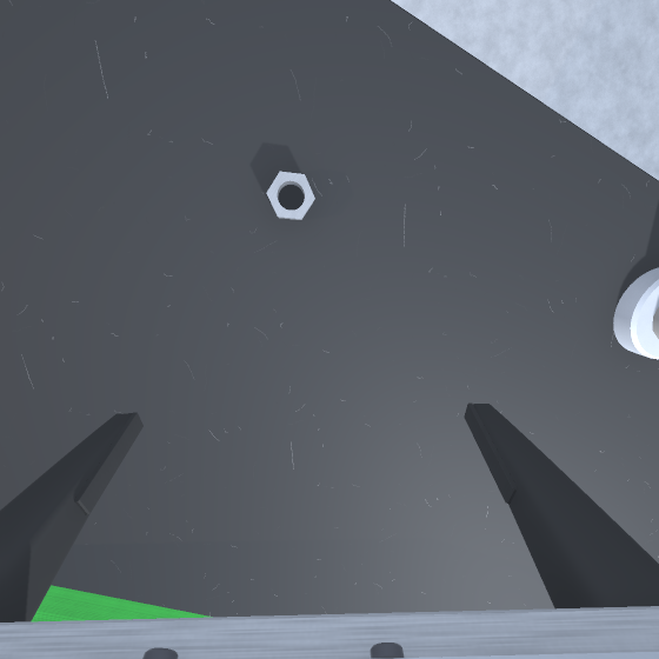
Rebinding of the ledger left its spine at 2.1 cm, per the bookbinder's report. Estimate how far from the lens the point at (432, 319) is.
roughly 29.9 cm
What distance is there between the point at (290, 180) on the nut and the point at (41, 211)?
roughly 19.2 cm
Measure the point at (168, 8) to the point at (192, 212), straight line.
roughly 13.1 cm
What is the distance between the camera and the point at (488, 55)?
roughly 105.1 cm
